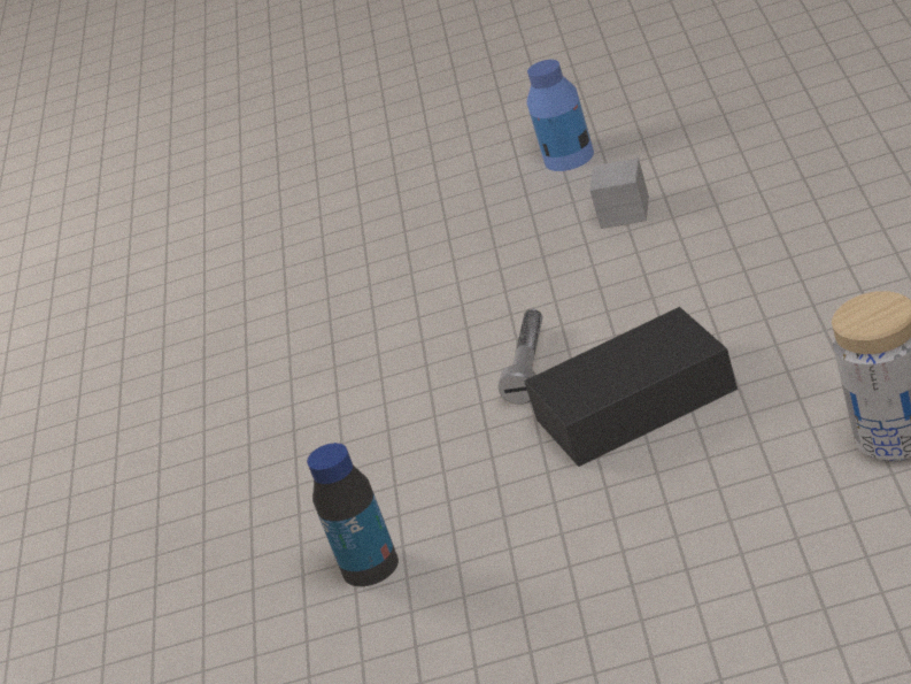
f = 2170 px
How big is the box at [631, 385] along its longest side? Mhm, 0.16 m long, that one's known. 0.16 m
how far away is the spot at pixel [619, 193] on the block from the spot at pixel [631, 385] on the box 0.33 m
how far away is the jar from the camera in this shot 1.61 m
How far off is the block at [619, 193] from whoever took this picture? 2.04 m
